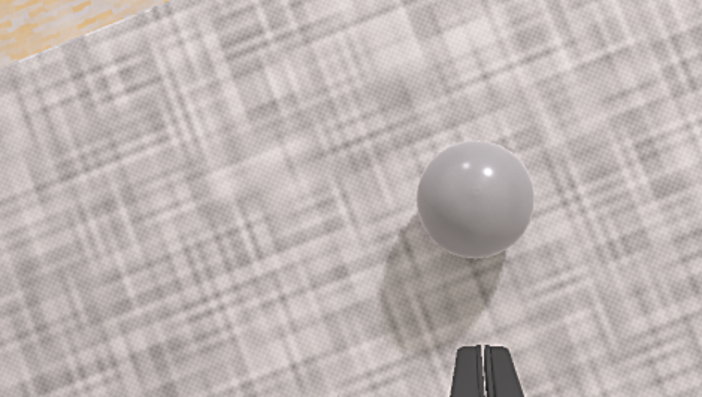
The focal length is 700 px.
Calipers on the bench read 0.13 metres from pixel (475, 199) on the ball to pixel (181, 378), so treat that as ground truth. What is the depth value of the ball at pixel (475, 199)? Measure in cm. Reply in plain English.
21.5 centimetres from the camera.
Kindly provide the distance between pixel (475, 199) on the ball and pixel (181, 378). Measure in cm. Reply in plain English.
13 centimetres
